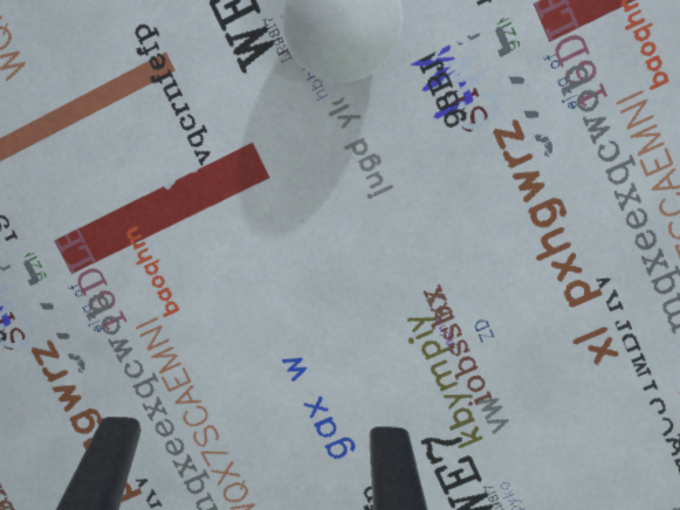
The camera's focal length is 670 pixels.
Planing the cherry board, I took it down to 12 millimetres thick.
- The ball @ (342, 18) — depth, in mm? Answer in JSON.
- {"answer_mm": 204}
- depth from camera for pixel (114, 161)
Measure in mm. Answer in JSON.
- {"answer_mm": 252}
